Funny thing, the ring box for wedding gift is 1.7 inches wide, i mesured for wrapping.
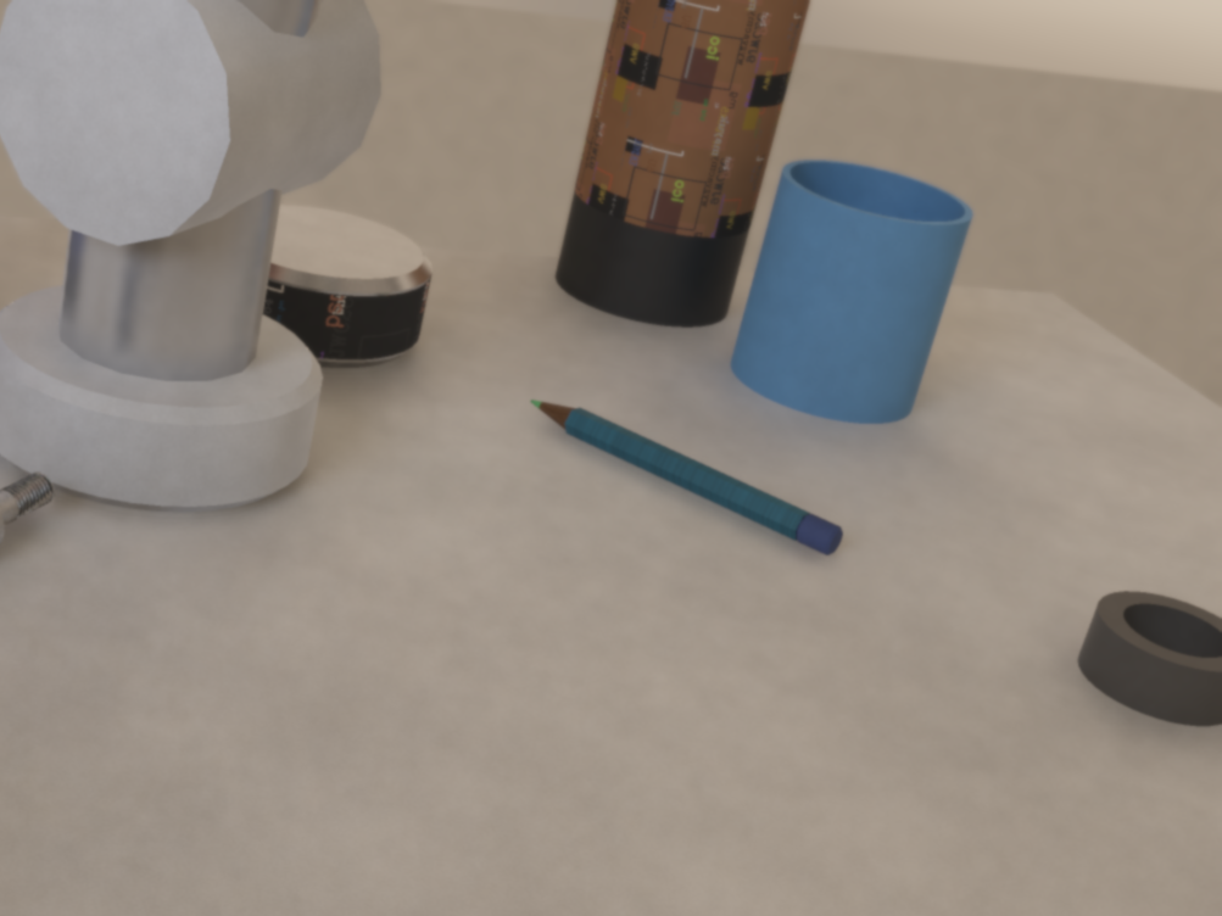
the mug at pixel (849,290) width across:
2.8 inches
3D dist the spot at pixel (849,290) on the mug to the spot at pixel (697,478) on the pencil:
4.7 inches
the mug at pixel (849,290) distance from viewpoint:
29.7 inches
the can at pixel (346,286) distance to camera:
28.3 inches
